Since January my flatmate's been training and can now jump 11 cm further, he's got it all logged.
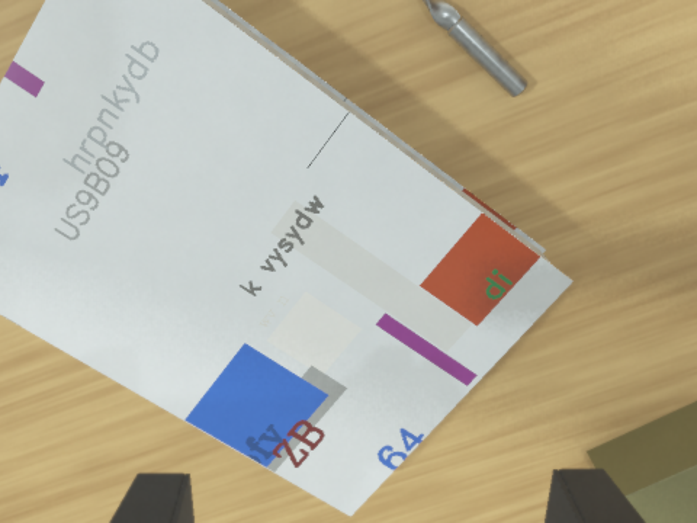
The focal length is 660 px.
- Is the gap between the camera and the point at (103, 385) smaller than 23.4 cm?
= no
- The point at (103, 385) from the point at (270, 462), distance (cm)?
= 8.1
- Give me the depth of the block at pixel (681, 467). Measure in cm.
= 26.7
